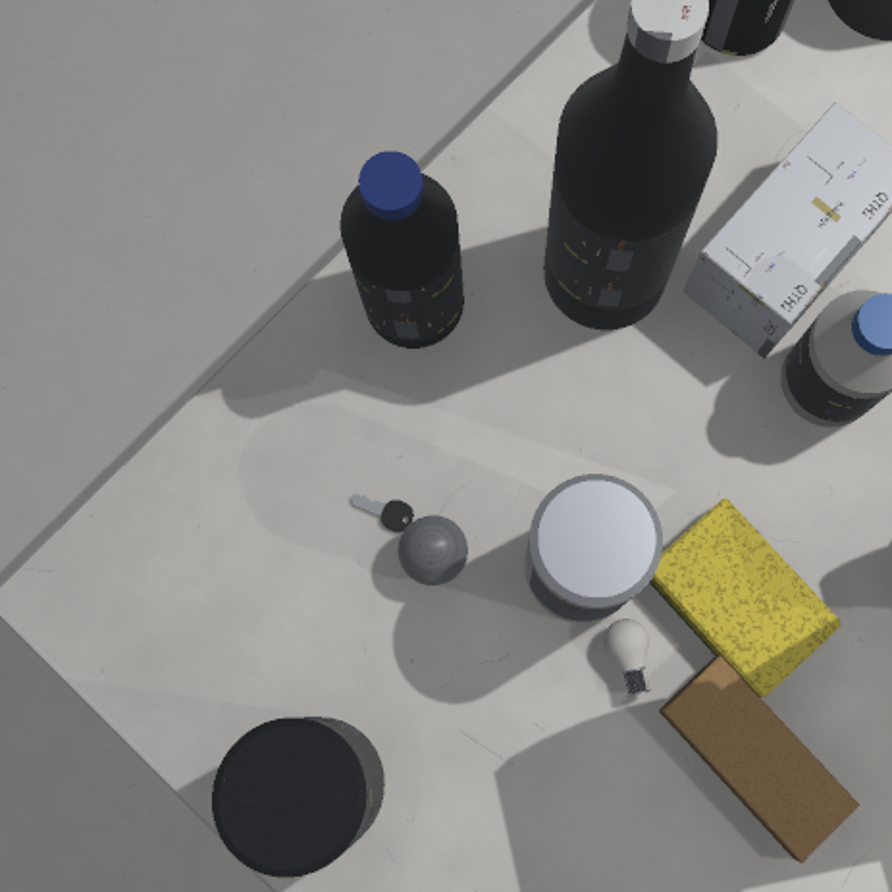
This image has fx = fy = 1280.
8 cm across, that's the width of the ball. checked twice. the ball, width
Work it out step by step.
Real size: about 8.0 cm (as stated)
So the width is 8.0 cm.
